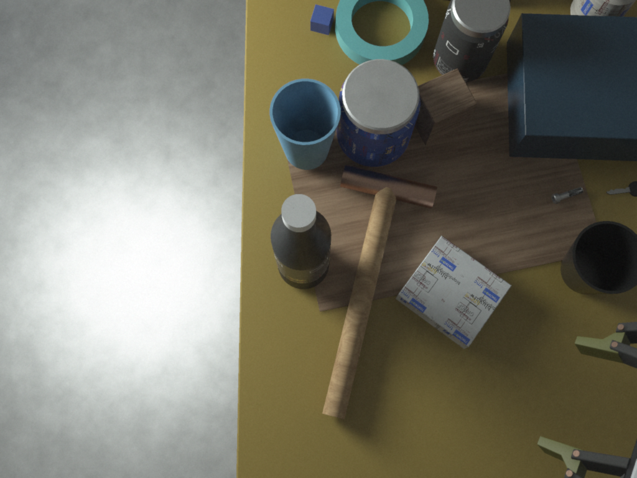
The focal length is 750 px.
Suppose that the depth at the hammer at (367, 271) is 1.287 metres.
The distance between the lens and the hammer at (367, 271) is 1.287 metres.
